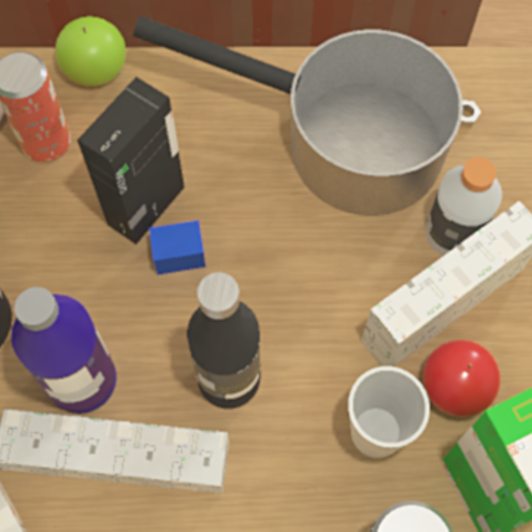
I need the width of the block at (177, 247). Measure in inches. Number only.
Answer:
1.8
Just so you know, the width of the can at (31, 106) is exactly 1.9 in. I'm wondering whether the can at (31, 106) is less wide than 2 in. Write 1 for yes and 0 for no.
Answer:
1
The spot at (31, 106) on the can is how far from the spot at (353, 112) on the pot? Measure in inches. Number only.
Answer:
12.7
